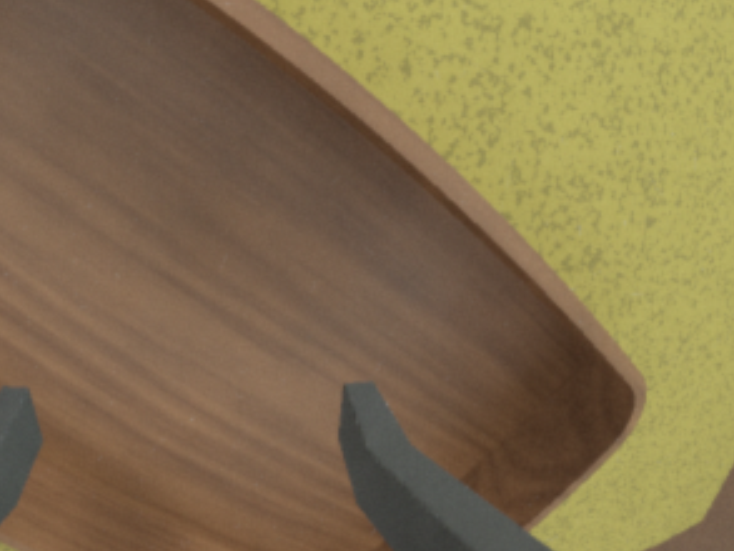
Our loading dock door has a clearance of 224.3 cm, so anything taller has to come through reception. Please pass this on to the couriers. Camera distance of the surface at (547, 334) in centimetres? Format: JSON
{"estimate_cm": 20}
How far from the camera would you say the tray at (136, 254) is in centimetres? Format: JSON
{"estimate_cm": 14.5}
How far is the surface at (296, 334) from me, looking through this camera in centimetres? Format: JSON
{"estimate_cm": 17}
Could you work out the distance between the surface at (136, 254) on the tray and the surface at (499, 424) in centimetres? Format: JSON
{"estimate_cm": 15.9}
